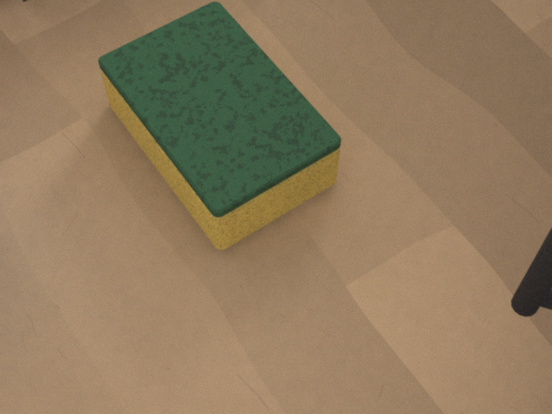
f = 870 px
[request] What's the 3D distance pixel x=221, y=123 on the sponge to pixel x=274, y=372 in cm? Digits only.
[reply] 11.9
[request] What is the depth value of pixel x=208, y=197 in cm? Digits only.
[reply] 39
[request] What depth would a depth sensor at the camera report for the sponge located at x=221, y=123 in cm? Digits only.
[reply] 41.2
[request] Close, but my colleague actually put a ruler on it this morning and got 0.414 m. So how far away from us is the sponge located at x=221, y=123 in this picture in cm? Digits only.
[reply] 41.4
